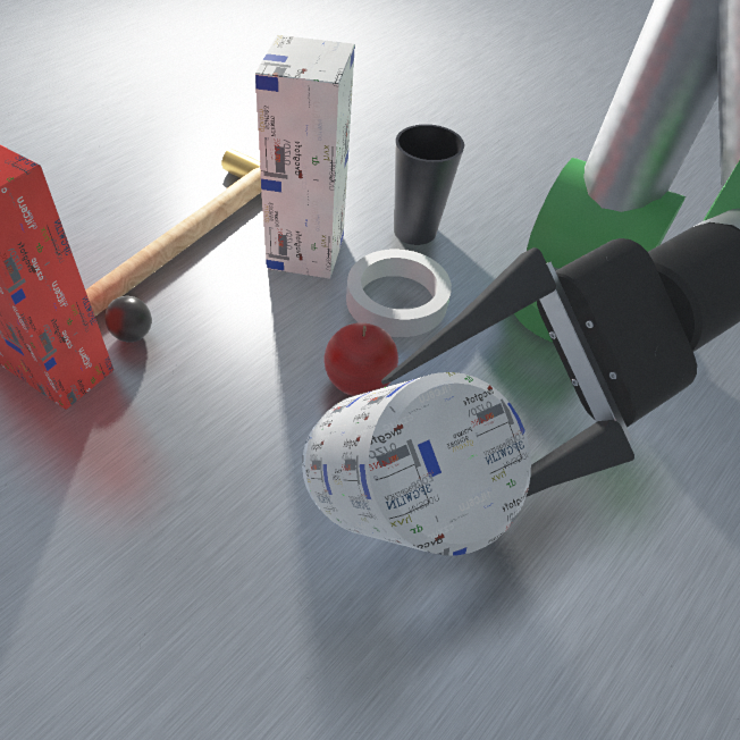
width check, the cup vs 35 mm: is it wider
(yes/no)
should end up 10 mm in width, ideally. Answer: Yes
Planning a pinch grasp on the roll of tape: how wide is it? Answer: ~101 mm
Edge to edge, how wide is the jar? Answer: ~82 mm
